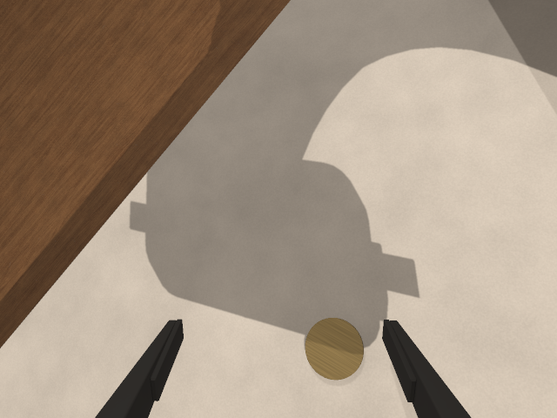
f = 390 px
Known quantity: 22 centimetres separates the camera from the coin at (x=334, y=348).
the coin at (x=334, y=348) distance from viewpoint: 22 centimetres
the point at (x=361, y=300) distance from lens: 22.5 centimetres
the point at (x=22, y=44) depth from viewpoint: 183.5 centimetres
